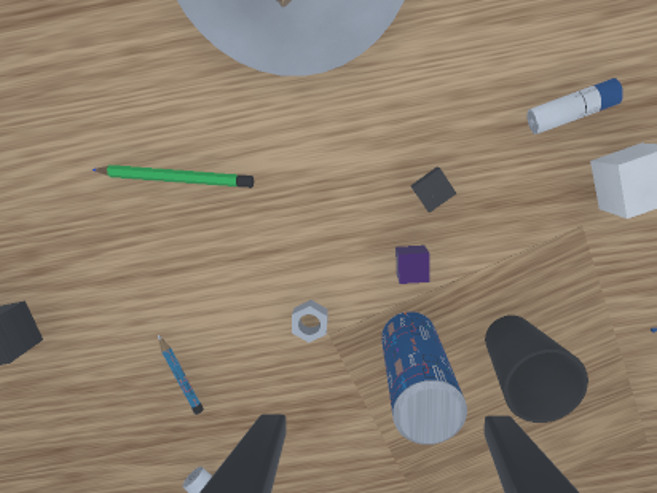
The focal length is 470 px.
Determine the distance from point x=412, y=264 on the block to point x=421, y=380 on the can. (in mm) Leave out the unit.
116
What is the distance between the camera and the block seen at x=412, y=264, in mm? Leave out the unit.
399
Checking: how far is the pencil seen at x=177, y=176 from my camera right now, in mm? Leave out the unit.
408
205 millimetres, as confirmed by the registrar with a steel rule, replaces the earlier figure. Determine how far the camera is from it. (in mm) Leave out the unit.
205
